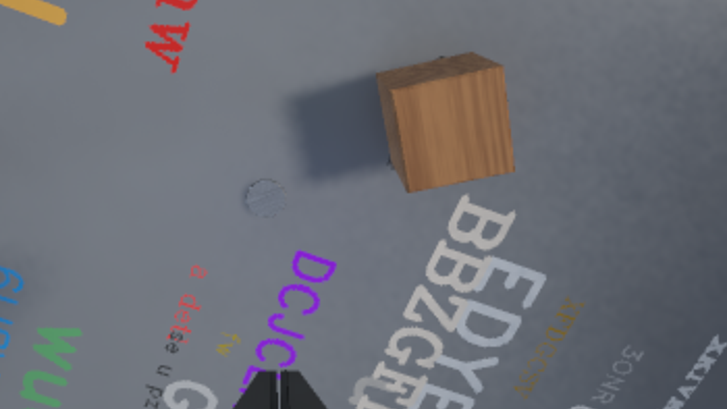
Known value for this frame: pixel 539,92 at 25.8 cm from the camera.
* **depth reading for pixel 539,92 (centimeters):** 25.8
